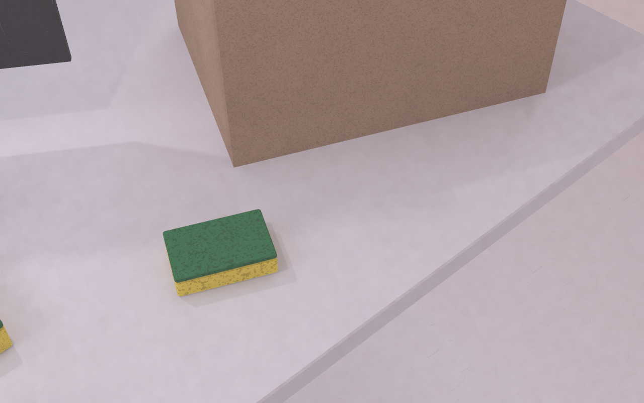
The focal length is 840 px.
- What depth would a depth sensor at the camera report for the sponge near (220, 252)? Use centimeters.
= 82.6
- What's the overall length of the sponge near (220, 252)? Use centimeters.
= 10.2
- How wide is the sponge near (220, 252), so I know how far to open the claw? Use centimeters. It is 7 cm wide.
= 7
